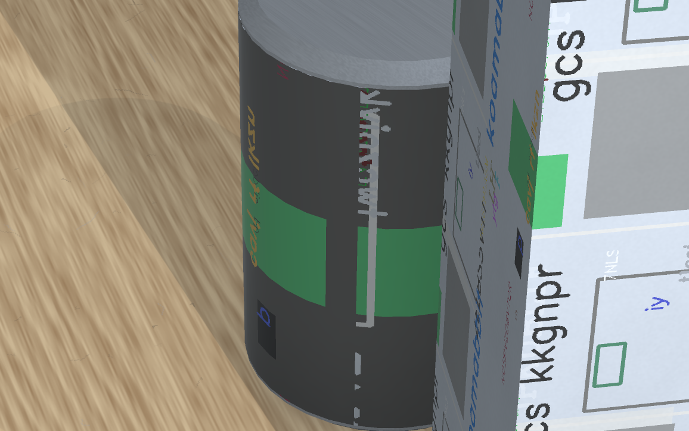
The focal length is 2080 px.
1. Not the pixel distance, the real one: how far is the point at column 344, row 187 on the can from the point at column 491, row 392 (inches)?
Looks like 3.4 inches.
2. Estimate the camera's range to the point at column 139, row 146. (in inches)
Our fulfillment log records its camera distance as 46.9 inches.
According to the information above, 46.9 inches.
